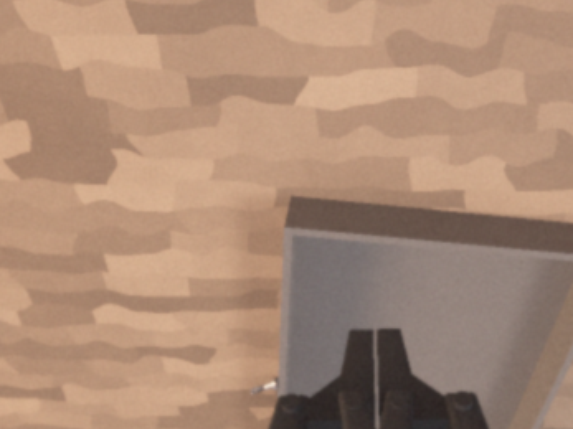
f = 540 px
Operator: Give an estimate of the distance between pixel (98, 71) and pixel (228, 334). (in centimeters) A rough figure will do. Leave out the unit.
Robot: 17
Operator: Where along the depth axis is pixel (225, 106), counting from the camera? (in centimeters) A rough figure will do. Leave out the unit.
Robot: 25
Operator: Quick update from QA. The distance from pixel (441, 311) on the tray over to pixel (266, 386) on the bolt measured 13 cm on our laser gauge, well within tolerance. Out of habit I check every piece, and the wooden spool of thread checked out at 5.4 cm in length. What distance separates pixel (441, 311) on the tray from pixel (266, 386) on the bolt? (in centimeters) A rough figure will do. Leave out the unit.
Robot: 13
